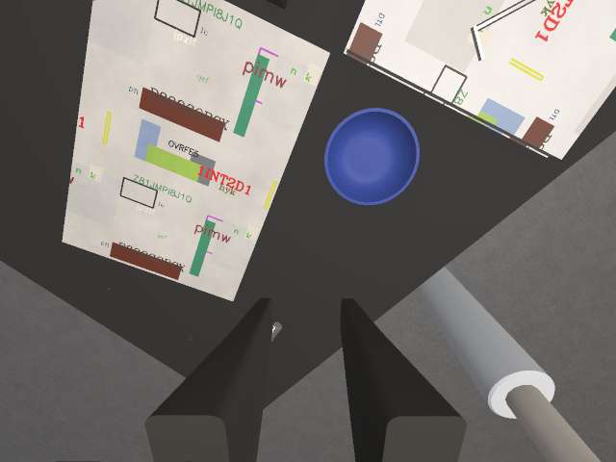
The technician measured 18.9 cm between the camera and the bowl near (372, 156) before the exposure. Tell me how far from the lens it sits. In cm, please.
18.9
